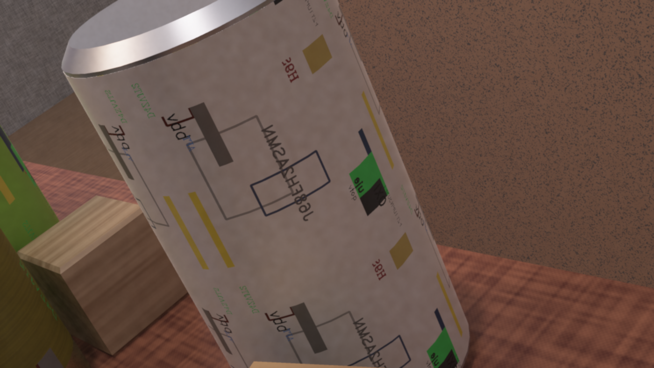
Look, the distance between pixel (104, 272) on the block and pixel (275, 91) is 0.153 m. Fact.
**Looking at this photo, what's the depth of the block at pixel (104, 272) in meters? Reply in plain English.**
Along the camera's viewing axis, the block at pixel (104, 272) is 0.318 m out.

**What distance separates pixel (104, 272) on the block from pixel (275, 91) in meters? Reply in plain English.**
The Euclidean distance from pixel (104, 272) on the block to pixel (275, 91) measures 0.153 m.

